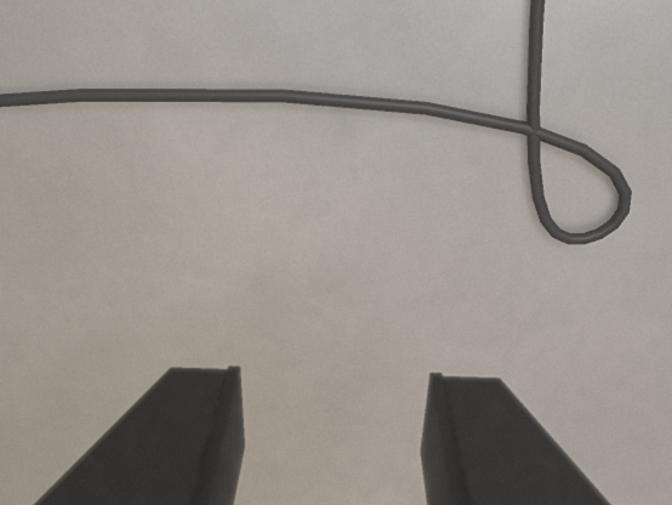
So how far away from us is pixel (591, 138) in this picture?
About 179 mm
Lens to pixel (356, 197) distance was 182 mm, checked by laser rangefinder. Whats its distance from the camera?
182 mm
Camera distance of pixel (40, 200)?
About 185 mm
